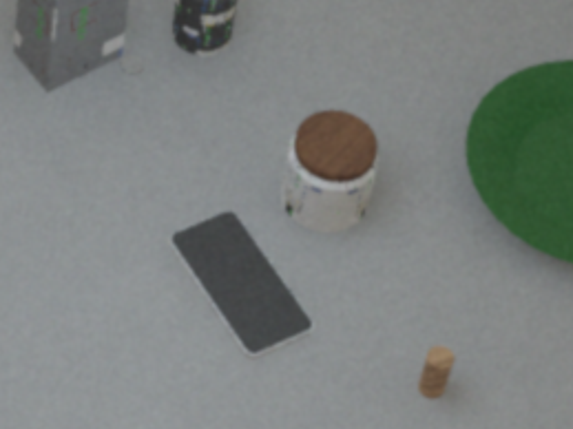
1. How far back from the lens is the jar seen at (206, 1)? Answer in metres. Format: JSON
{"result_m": 2.65}
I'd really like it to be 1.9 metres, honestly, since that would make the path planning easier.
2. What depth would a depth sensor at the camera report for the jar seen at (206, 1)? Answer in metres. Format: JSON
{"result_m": 2.65}
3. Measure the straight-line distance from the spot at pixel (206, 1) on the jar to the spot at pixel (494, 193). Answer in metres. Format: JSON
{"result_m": 0.35}
